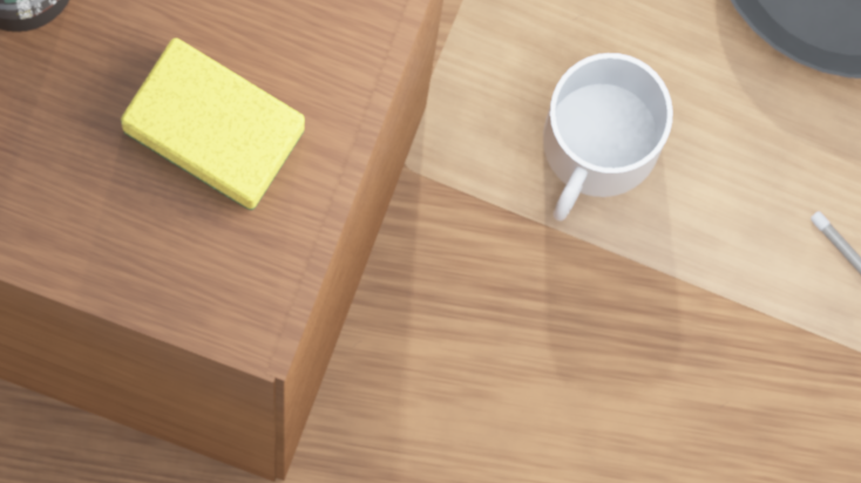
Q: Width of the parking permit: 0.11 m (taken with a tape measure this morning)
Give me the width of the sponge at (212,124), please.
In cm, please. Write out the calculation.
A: Depth ≈ 288.2 cm
Edges: (184, 170), (241, 78)
Apparent size = sqrt((241 - 184)^2 + (170 - 78)^2) = 108 px
Focal length ≈ 4530 px
Actual size = depth * apparent size / focal length = 288.2 * 108 / 4530 = 6.9 cm
